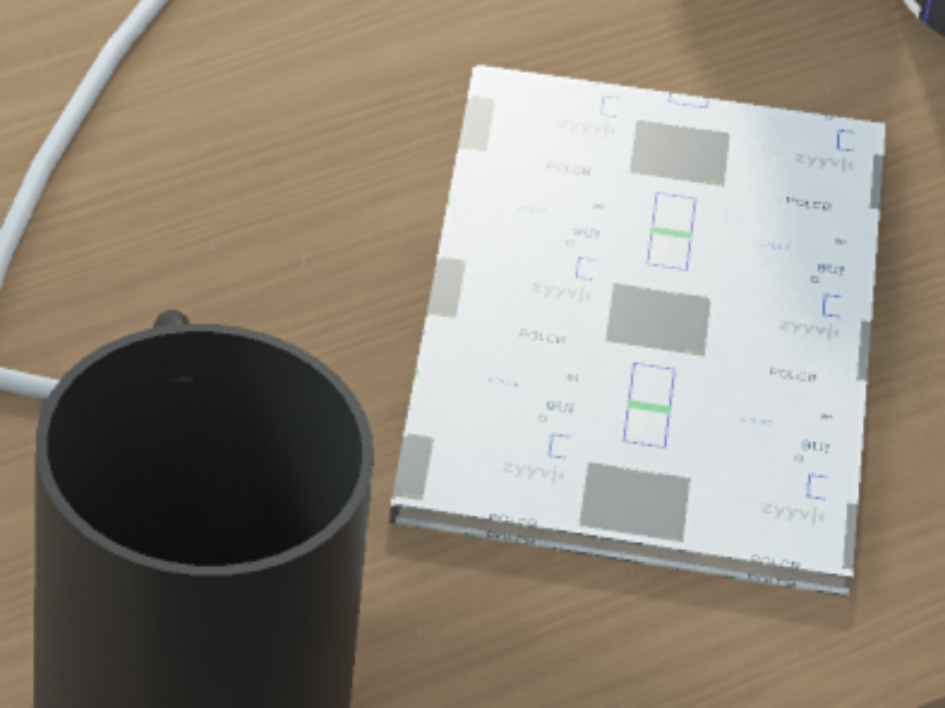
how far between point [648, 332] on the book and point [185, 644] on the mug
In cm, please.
25 centimeters
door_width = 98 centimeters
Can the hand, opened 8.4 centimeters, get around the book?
no
